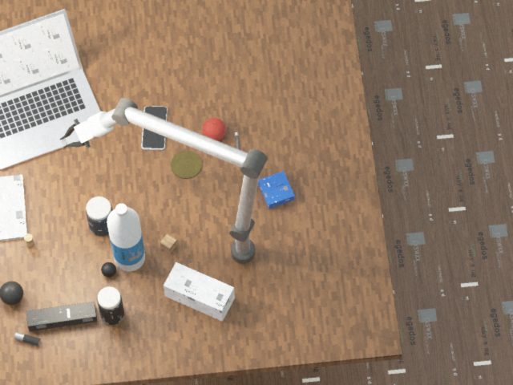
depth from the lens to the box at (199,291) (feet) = 16.8
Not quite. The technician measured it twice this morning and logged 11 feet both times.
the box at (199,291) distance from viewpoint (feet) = 11
